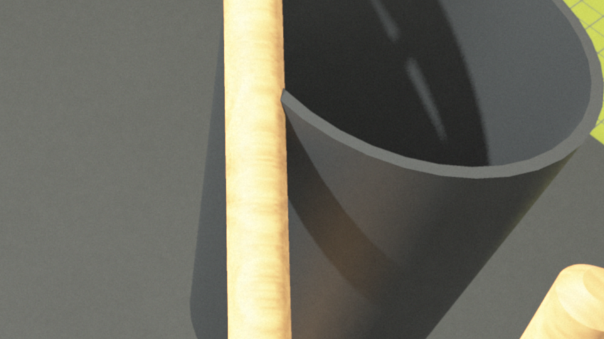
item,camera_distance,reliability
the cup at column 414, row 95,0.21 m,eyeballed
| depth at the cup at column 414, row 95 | 0.35 m |
